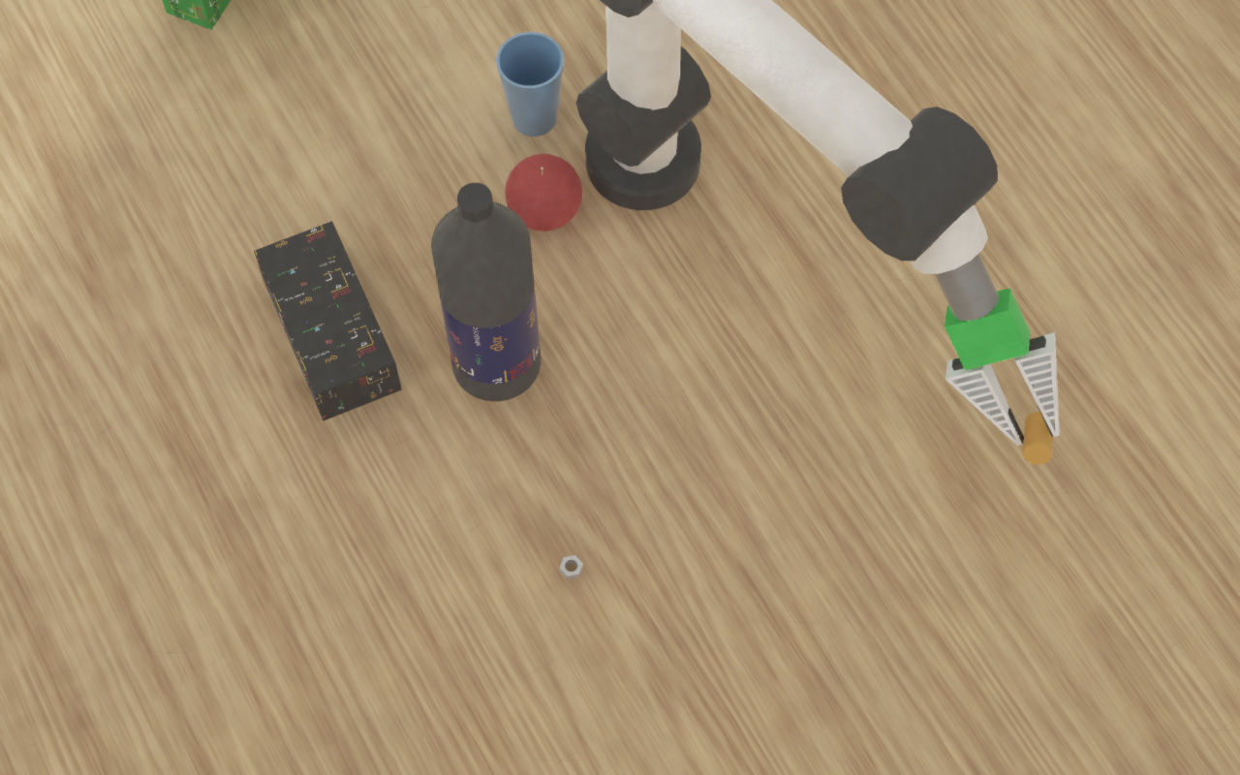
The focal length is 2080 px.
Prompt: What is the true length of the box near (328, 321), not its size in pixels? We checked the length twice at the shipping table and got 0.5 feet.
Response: 0.5 feet

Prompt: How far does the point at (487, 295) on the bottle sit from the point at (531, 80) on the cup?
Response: 1.1 feet

